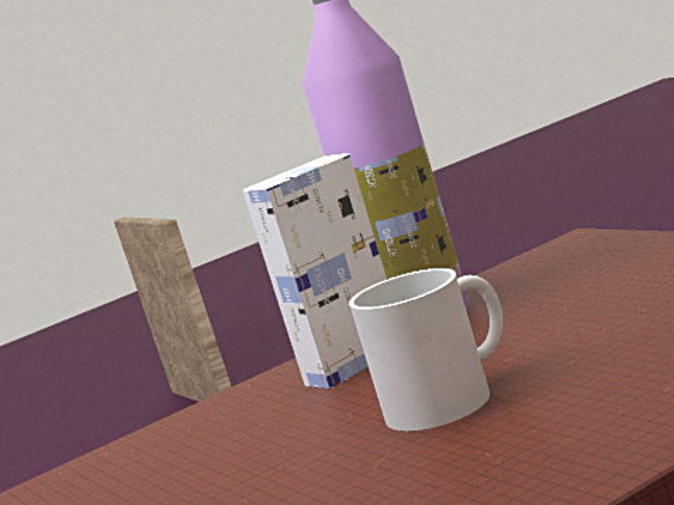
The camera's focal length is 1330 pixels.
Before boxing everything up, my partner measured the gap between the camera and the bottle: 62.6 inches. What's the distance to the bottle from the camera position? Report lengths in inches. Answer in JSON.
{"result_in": 62.6}
